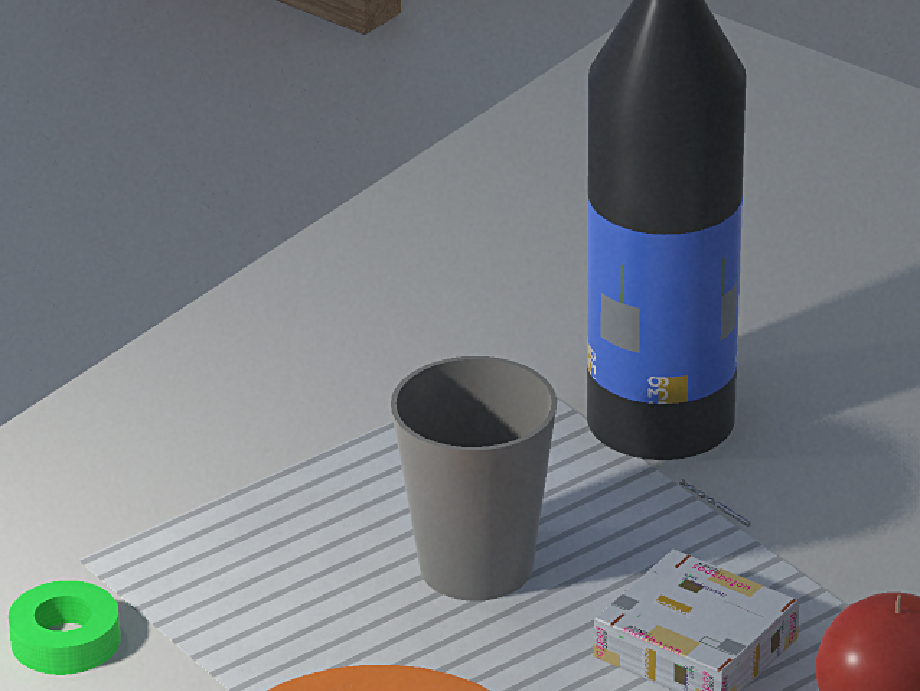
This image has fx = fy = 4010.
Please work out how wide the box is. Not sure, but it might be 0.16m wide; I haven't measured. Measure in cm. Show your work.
Distance: about 218.4 cm
Edges: (620, 596), (771, 660)
Apparent size = sqrt((771 - 620)^2 + (660 - 596)^2) = 164 px
Real size = distance * apparent size / focal length = 218.4 * 164 / 4010 = 8.9 cm
